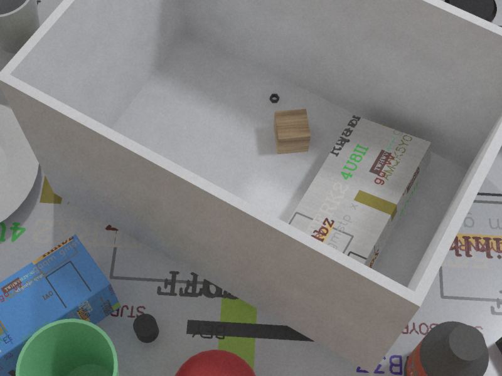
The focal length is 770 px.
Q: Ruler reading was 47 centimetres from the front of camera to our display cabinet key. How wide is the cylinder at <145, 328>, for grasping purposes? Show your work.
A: Depth ≈ 73.5 cm
Edges: (135, 332), (156, 323)
Apparent size = √((156 − 135)² + (332 − 323)²) = 23 px
Actual size = depth × apparent size ÷ focal length = 73.5 × 23 ÷ 770 = 2.2 cm
